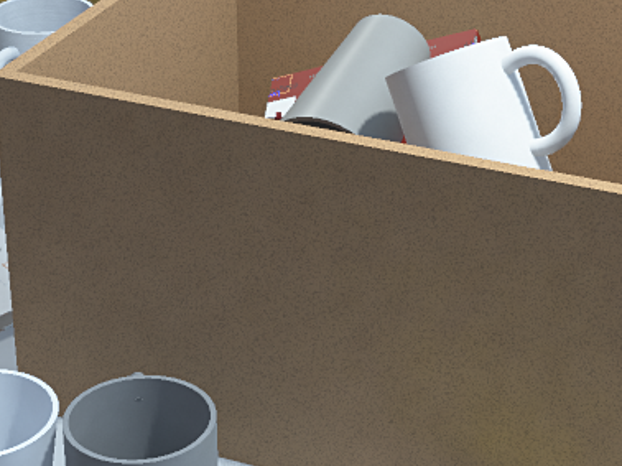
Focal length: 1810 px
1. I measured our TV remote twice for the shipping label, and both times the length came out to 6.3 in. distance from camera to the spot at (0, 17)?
approximately 56.7 in
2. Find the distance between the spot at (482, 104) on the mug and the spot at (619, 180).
approximately 11 in
